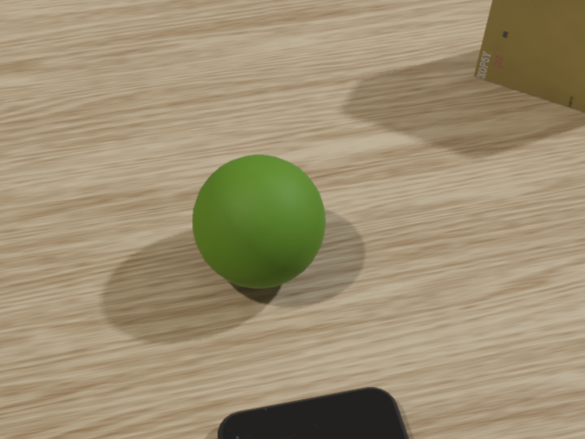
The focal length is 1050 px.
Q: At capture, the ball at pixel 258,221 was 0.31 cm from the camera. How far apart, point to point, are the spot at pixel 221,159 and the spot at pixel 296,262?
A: 9.7 cm.
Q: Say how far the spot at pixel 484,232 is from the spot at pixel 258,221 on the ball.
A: 12.2 cm.
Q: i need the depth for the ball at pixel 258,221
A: 0.31 cm can't be right. It looks like about 41.8 cm.
